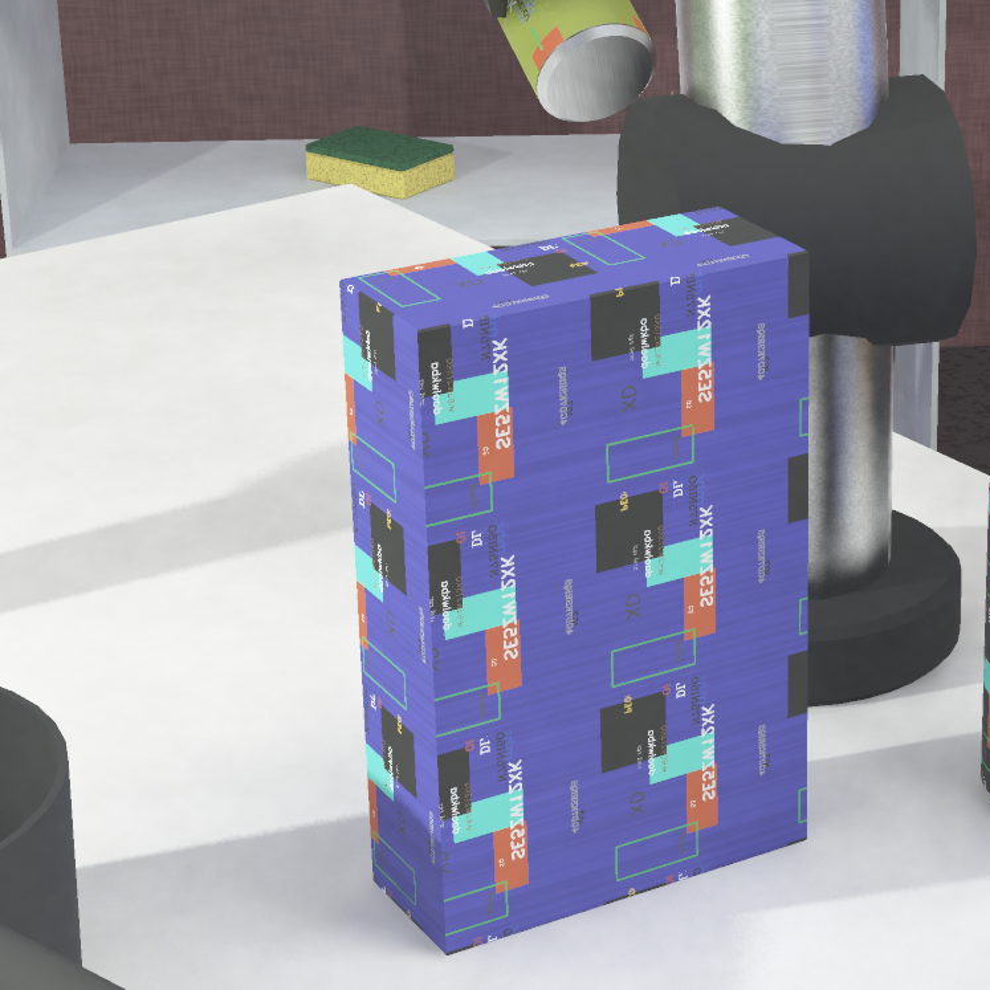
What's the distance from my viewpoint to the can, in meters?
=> 1.531 meters
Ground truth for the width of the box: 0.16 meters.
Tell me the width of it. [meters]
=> 0.16 meters
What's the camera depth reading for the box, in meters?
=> 1.019 meters
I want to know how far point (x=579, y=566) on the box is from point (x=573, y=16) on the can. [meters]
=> 0.576 meters
